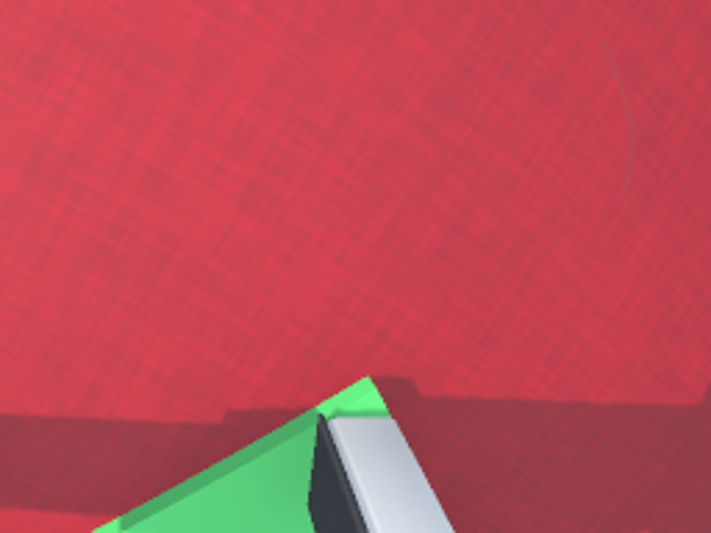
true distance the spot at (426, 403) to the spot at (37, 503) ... 6.3 centimeters
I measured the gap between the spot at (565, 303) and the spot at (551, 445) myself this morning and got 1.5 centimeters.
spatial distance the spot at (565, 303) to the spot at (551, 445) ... 1.5 centimeters
